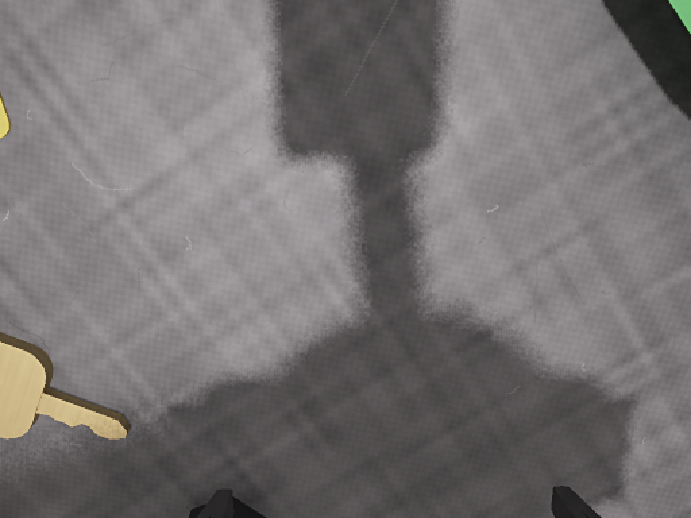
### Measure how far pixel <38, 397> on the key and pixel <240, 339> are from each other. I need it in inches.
approximately 1.9 inches

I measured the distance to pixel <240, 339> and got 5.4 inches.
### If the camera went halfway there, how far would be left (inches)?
2.7 inches

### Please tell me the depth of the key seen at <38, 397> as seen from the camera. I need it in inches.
approximately 5.4 inches

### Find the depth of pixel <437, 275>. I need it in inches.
approximately 5.2 inches

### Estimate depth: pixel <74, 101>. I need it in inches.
approximately 4.8 inches

